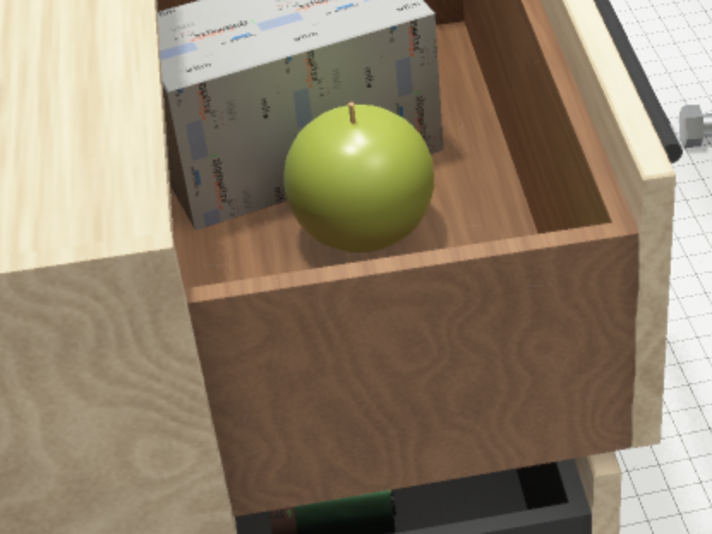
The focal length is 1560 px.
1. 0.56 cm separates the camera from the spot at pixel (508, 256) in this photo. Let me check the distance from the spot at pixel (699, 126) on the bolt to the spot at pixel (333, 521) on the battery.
0.409 m
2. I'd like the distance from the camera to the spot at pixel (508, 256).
0.56 cm can't be right. It looks like about 0.56 m.
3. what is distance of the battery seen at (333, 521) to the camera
The depth is 0.783 m.
